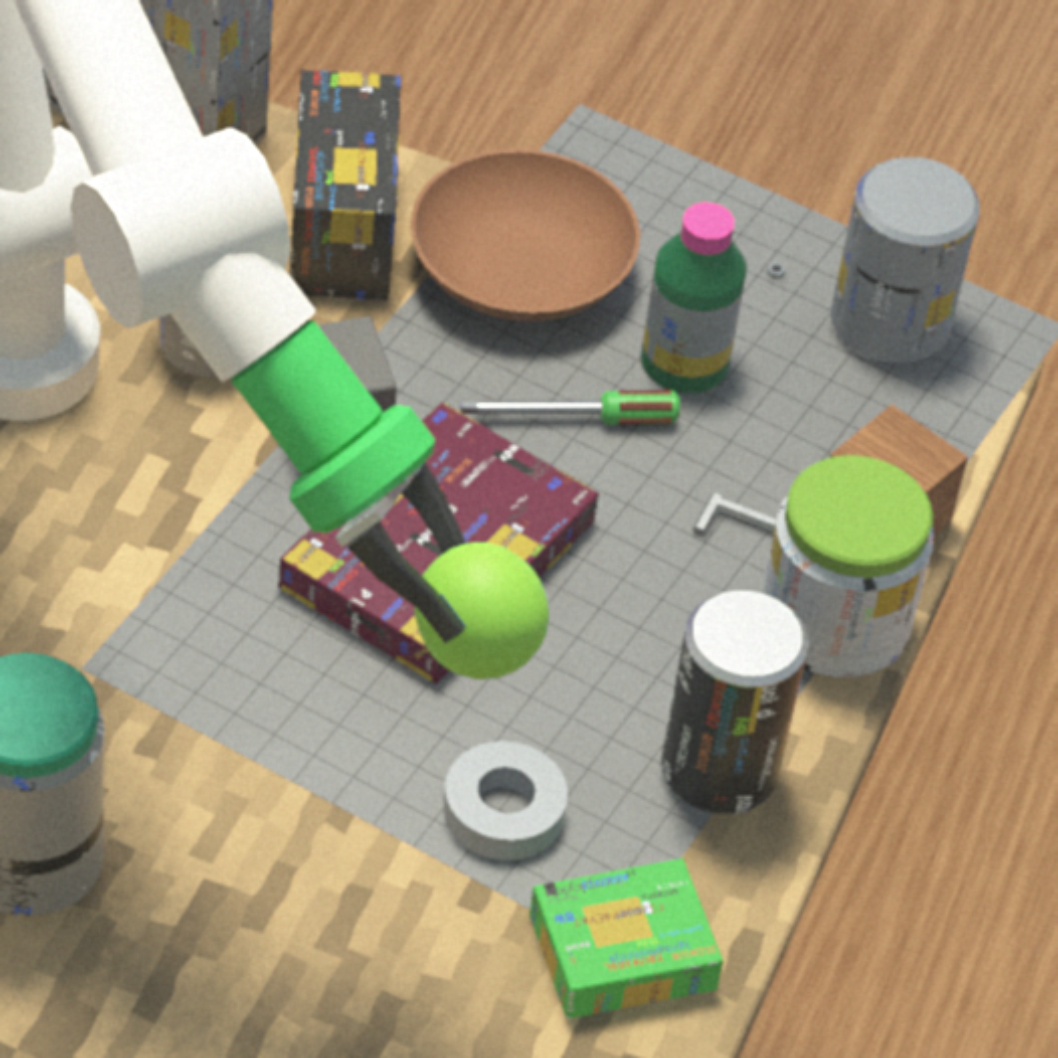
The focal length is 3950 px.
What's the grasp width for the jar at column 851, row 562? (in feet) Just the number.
0.3
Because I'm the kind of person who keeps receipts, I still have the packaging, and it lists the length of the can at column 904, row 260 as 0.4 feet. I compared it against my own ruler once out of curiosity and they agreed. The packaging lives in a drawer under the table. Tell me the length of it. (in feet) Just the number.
0.4
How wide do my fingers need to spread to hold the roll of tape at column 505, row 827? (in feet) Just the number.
0.2
